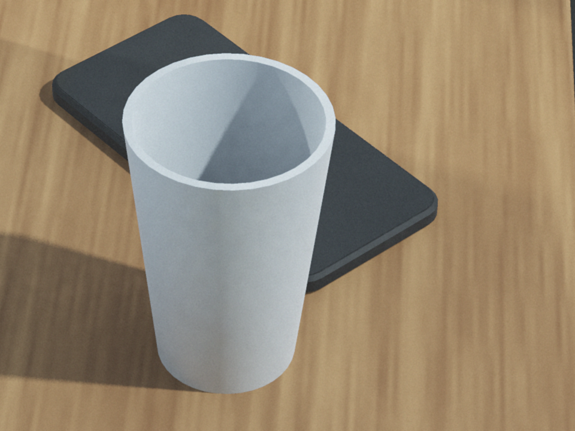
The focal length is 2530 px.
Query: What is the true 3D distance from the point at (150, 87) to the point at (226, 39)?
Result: 17.4 centimeters.
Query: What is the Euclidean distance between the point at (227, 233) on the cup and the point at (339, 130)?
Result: 16.3 centimeters.
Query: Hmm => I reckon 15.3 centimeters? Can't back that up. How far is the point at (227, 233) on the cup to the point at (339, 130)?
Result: 16.3 centimeters.
